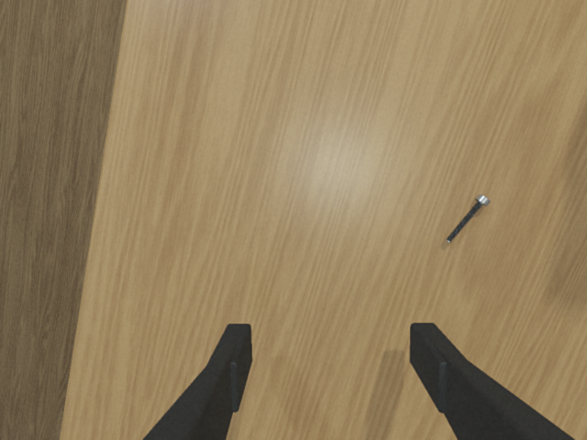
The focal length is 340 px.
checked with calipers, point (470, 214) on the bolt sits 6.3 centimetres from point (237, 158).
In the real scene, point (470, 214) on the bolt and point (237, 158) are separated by 6.3 centimetres, point to point.
